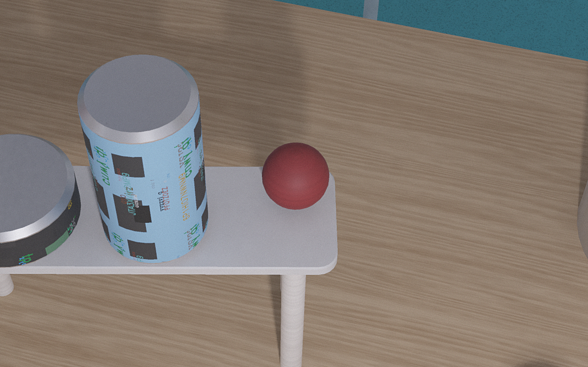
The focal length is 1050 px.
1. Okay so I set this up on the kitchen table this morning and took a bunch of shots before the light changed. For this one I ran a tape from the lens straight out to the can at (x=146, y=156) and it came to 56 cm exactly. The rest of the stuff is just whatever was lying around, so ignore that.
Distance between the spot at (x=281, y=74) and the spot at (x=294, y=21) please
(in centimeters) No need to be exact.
7 cm.
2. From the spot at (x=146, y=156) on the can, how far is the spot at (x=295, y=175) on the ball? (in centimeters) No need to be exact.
11 cm.
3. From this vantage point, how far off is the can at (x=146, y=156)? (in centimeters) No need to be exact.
56 cm.
